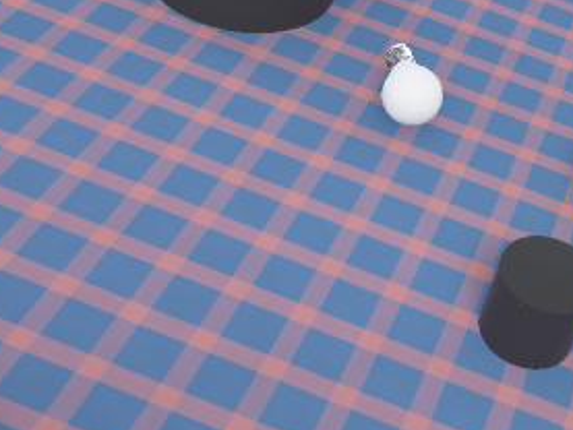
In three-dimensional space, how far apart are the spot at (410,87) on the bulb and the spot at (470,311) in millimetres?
99mm.
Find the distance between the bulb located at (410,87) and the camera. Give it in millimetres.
410mm.
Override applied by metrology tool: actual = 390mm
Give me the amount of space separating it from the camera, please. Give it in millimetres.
390mm.
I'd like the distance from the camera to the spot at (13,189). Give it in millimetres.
360mm.
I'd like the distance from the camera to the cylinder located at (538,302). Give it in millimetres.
310mm.
